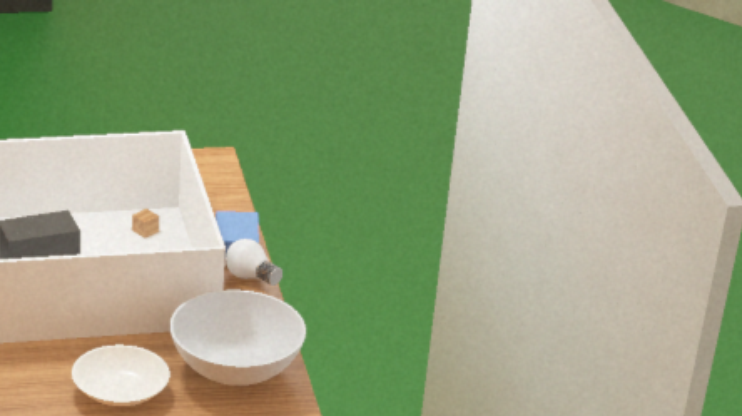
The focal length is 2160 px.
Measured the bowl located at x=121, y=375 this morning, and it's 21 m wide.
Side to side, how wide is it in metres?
About 0.12 m, going by the photo. Is 21 m a typo?
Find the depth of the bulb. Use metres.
Looks like 2.82 m.
